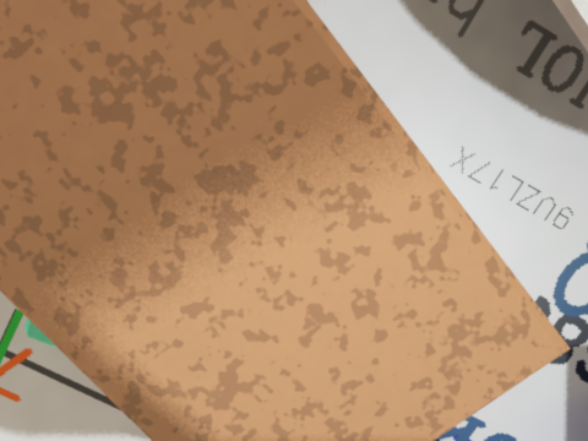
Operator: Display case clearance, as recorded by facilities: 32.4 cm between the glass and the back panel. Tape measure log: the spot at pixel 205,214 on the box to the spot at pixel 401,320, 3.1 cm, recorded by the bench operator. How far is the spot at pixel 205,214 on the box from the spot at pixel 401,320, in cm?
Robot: 3.1
